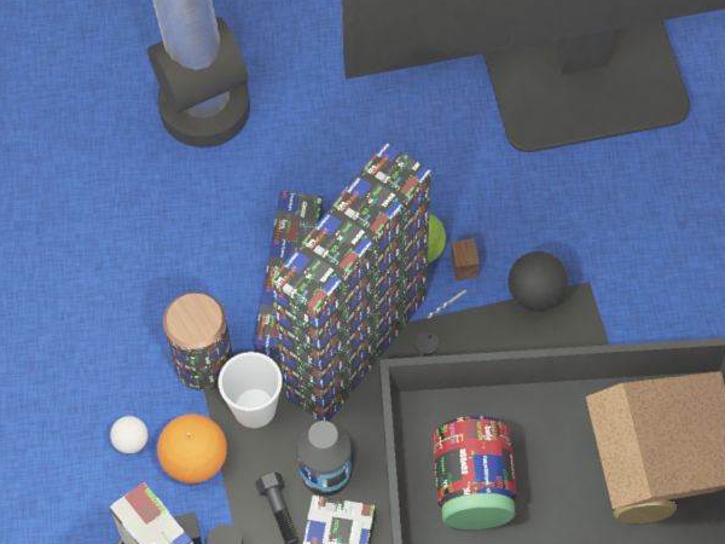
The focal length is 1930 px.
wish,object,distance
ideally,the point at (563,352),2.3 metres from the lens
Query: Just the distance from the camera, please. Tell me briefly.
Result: Around 2.05 metres.
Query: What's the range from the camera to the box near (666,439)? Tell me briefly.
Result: Close to 1.94 metres.
